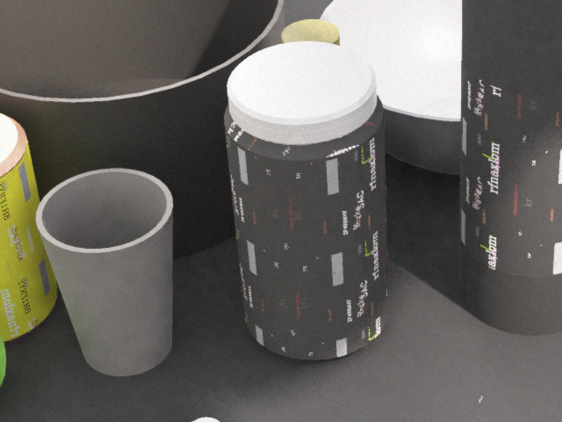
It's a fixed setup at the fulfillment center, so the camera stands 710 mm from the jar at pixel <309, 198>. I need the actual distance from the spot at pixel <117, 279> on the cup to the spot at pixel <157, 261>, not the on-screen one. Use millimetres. About 22 mm.
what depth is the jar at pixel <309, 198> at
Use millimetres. 710 mm.
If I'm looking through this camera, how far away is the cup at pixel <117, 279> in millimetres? About 732 mm.
